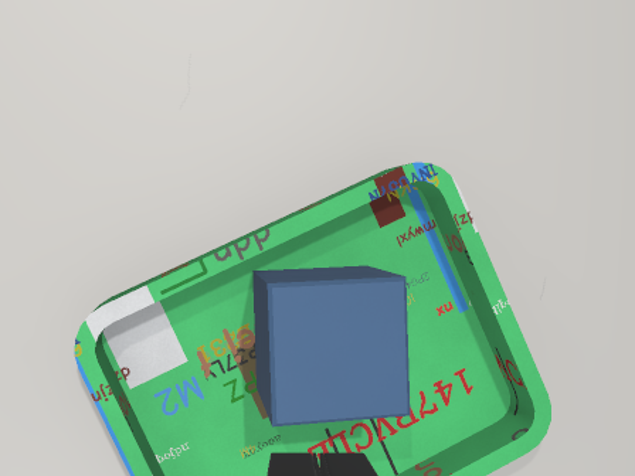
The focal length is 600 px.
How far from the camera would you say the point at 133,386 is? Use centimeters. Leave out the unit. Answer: 21.5
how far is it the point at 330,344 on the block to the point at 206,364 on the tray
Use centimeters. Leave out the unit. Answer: 5.9
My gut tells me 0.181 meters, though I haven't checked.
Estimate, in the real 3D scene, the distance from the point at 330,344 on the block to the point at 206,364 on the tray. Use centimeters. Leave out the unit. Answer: 5.9
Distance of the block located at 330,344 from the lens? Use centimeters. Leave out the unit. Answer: 18.5
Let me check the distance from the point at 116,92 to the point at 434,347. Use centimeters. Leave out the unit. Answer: 15.4
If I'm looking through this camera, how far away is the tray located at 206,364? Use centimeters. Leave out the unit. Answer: 22.1
